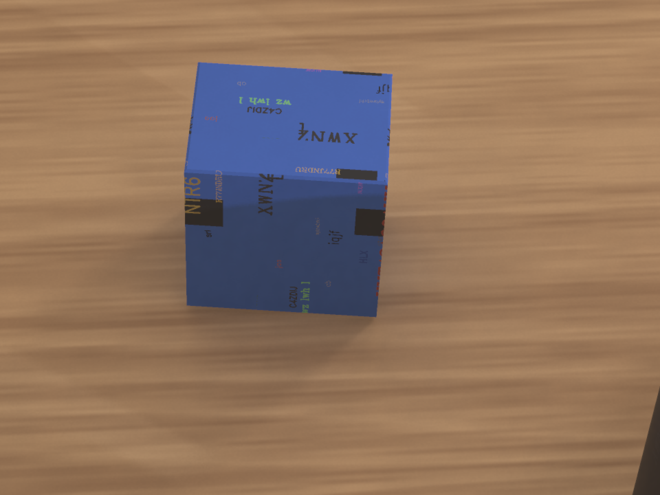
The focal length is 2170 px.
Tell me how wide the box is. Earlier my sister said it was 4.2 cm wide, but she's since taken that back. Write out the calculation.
Depth ≈ 67.2 cm
Opposite edges: (184, 183), (386, 195)
Apparent size = √((386 − 184)² + (195 − 183)²) = 202 px
Physical size = depth × apparent size / focal length = 67.2 × 202 / 2170 = 6.3 cm
